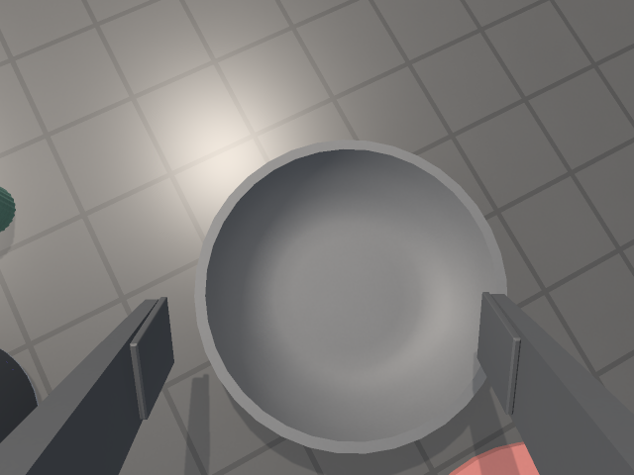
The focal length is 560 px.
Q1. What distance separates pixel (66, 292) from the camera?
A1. Approximately 174 mm.

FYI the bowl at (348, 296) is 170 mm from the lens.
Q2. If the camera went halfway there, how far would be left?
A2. Going by the figure you gave, it's 85 mm.

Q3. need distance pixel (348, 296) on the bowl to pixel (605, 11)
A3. Straight line: 140 mm.

